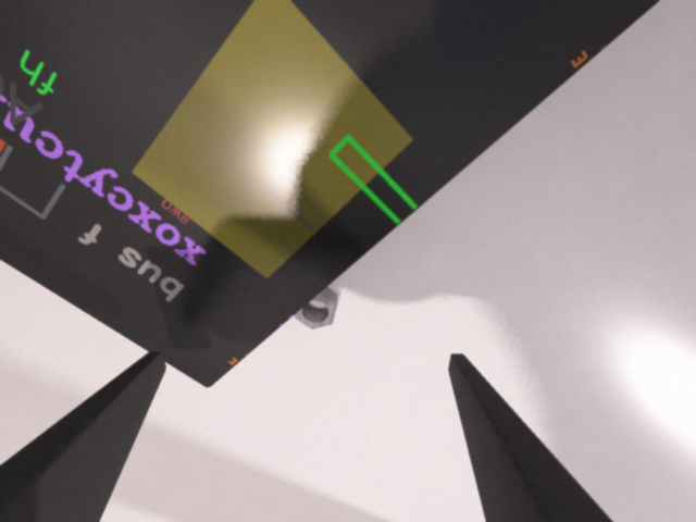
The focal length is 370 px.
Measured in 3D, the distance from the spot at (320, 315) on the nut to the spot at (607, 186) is 117 mm.
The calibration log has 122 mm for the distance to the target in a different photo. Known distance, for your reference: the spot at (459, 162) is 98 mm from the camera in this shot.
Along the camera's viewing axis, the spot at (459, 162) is 98 mm out.
